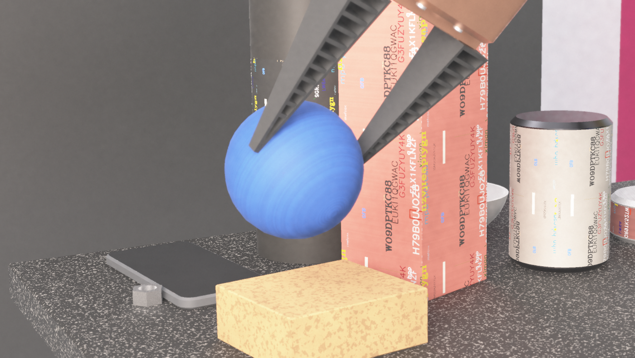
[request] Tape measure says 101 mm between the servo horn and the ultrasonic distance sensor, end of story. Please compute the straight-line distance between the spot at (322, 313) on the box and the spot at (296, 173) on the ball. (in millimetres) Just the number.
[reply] 138
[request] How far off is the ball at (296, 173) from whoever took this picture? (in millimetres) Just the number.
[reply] 495
